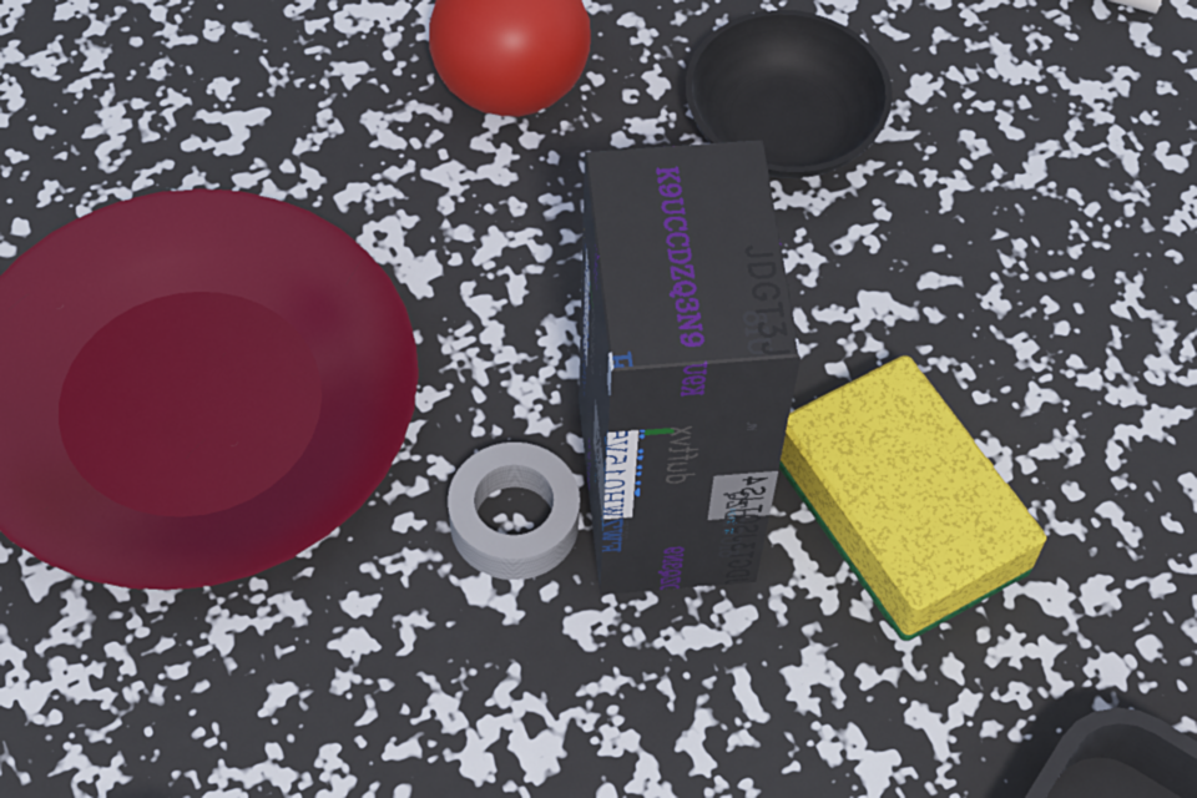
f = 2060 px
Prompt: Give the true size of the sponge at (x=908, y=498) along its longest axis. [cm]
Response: 10.2 cm

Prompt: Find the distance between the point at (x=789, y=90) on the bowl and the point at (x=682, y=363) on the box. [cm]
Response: 31.1 cm

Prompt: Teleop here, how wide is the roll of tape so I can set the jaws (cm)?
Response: 5.2 cm

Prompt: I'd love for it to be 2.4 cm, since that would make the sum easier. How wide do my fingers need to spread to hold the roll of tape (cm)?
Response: 5.2 cm

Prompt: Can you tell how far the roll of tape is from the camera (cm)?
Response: 83.5 cm

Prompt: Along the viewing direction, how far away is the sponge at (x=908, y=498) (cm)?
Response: 80.9 cm

